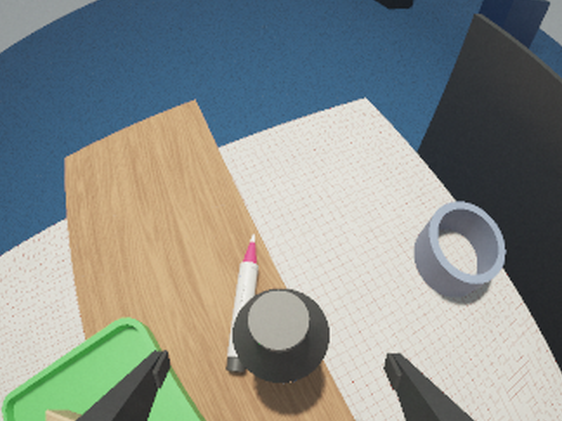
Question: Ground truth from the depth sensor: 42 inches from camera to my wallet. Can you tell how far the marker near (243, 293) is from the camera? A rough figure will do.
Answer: About 12 inches.

